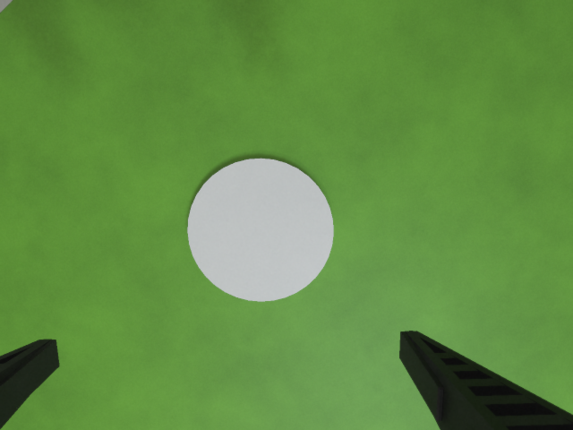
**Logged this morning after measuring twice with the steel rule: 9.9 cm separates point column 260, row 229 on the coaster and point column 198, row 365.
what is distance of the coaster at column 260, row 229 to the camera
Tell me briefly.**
21.9 cm from the camera.

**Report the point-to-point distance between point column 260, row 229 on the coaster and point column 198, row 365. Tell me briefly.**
9.9 cm

